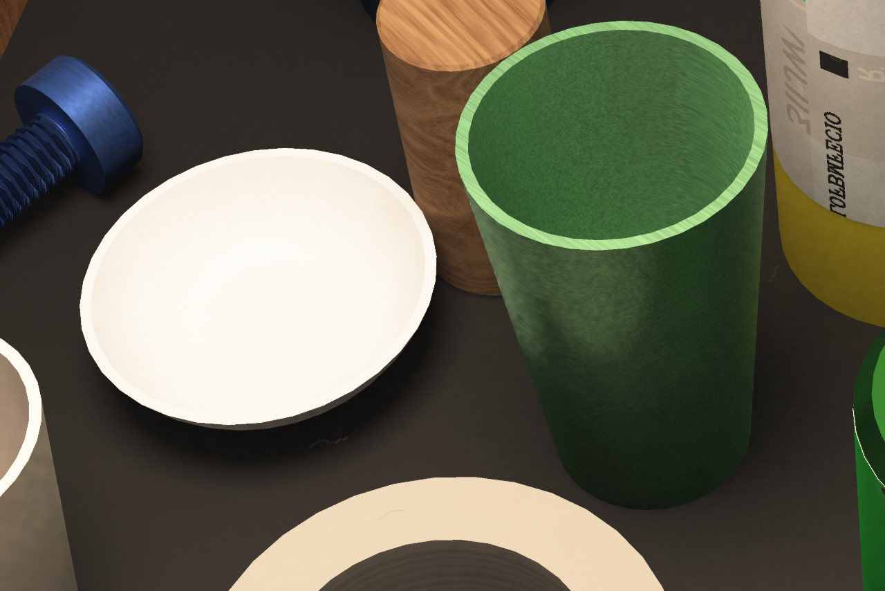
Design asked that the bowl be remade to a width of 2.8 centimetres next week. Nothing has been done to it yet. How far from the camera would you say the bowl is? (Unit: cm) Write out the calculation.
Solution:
Actual size: about 9.6 cm
Endpoints: (87, 347), (430, 232)
Apparent size = sqrt((430 - 87)^2 + (347 - 232)^2) = 362 px
Focal length: about 2950 px
Distance = focal length * actual size / apparent size = 2950 * 9.6 / 362 = 78.2 cm
